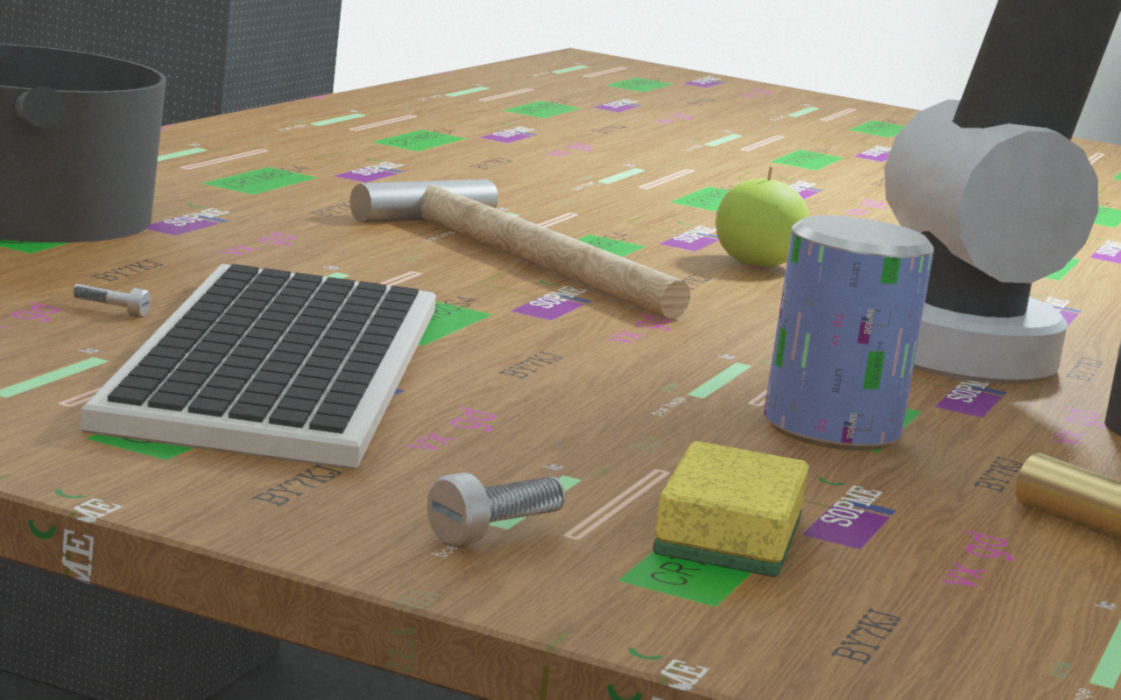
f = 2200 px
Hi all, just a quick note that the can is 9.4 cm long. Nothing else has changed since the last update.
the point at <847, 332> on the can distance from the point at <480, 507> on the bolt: 21.2 cm
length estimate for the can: 9.4 cm
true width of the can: 5.5 cm
